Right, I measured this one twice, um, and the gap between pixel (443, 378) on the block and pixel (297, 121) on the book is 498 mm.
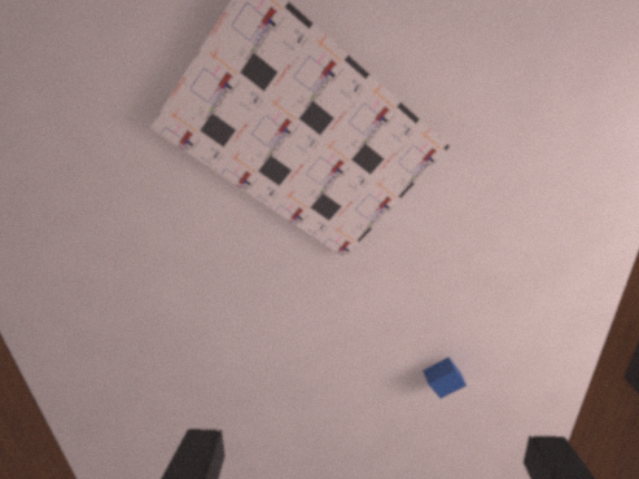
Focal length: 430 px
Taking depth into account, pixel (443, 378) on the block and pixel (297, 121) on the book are 498 mm apart.
